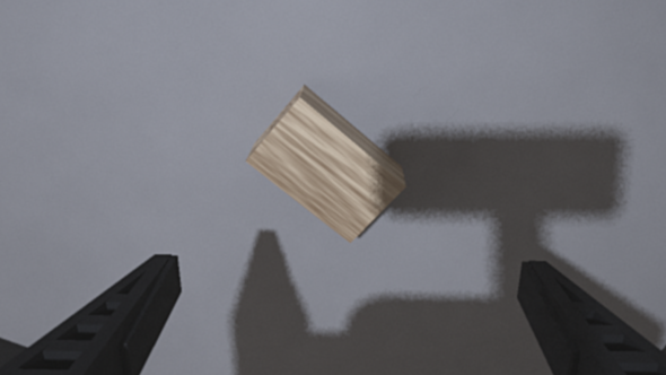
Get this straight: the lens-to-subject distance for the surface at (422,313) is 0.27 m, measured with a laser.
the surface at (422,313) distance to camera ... 0.27 m
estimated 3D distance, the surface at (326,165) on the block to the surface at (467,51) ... 0.07 m
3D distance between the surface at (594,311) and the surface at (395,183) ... 0.11 m
